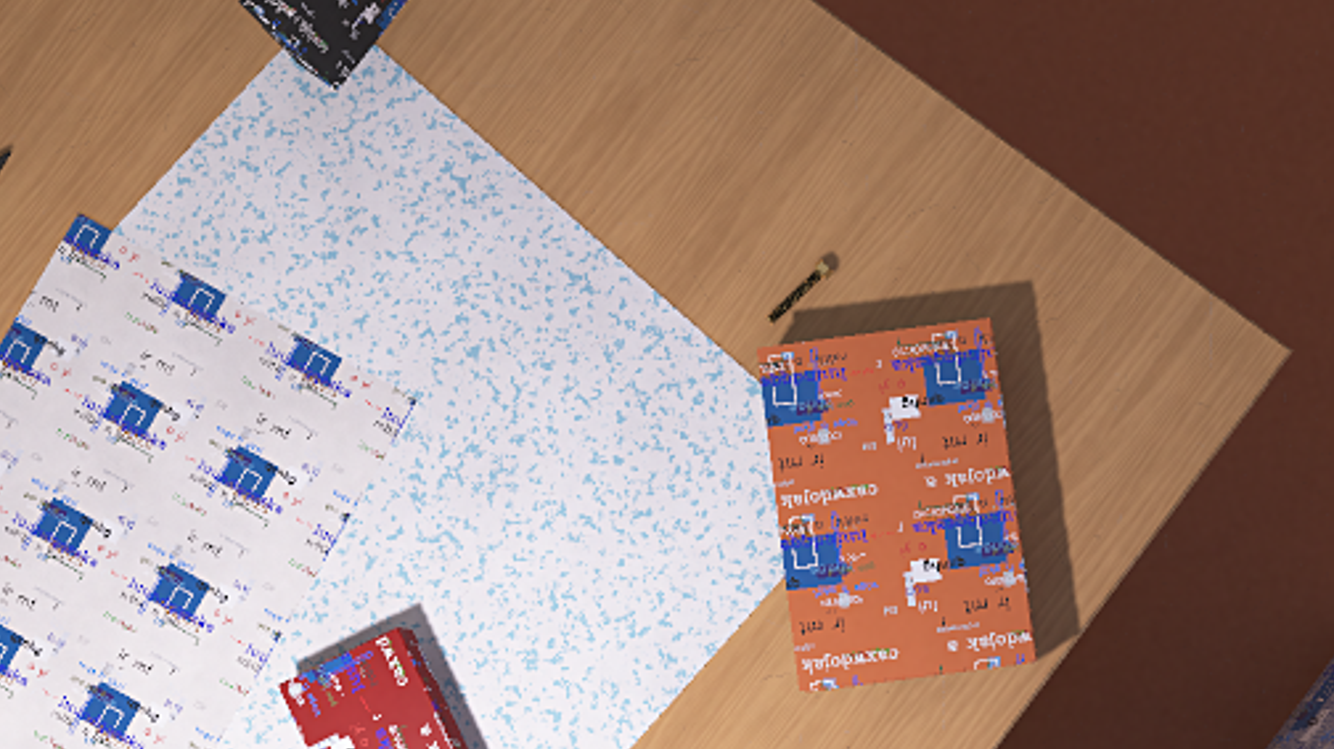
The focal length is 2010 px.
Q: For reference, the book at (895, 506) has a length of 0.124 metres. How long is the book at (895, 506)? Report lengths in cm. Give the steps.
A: Real size ≈ 12.4 cm, as given
Answer: 12.4 cm
